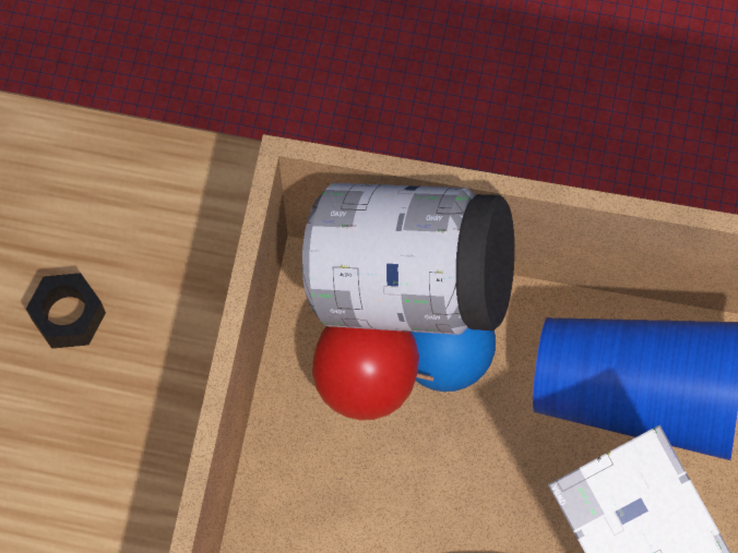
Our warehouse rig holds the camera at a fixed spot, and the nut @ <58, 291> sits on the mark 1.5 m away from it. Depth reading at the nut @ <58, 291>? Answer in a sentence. No need to estimate: it's 1.5 m.
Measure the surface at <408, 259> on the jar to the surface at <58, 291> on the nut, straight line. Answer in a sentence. I get 0.35 m.
